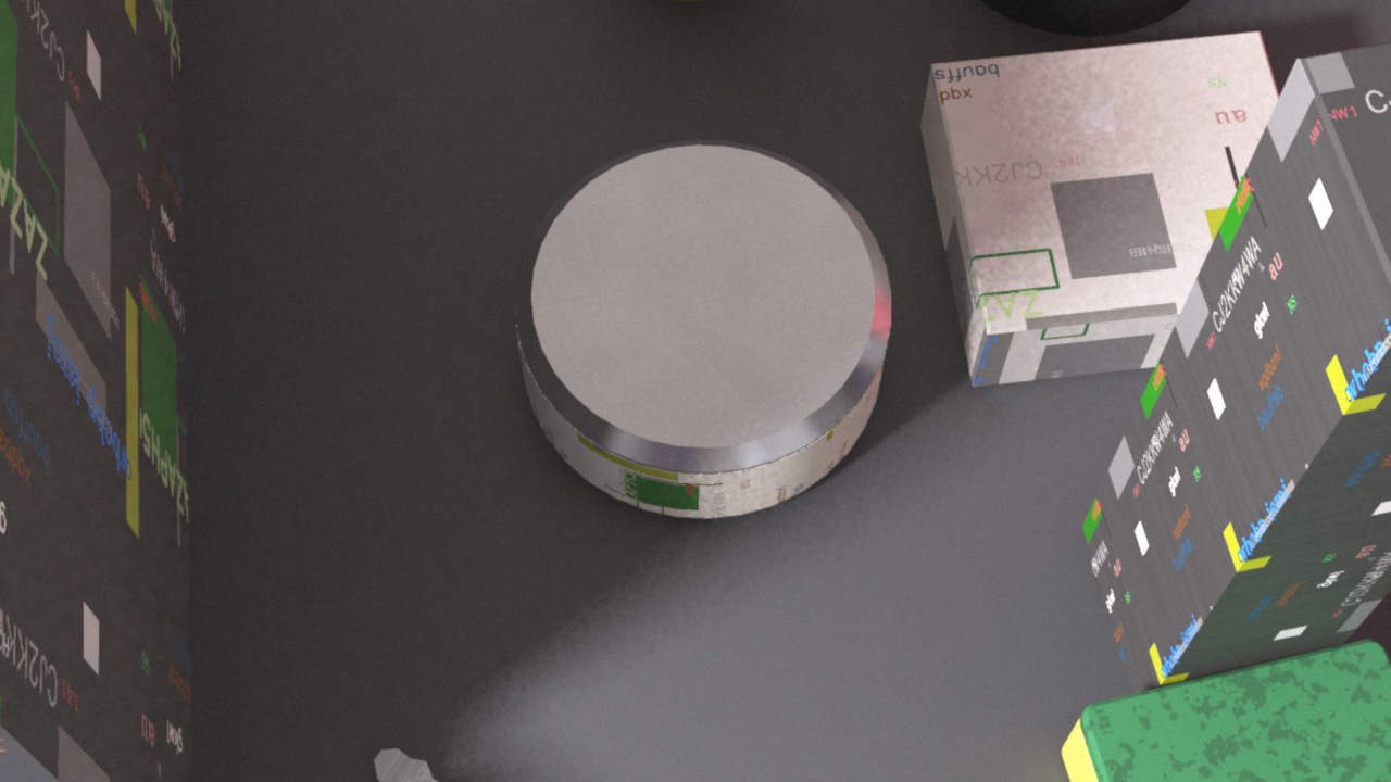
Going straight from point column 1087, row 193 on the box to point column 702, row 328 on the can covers 9.8 centimetres.
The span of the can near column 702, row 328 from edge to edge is 8.3 centimetres.
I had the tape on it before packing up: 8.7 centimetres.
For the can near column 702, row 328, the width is 8.7 centimetres.
